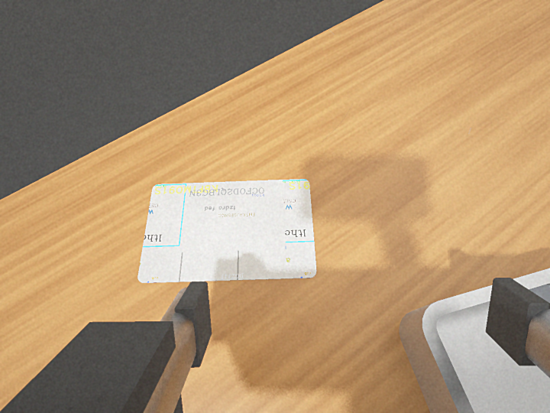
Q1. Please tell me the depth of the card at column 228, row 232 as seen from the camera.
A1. 16.1 cm from the camera.

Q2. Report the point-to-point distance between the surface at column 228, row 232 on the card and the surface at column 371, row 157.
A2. Approximately 9 cm.

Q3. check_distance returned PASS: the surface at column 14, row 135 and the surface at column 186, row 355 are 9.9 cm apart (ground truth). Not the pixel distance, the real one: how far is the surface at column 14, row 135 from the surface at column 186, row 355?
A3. I get 9.9 cm.

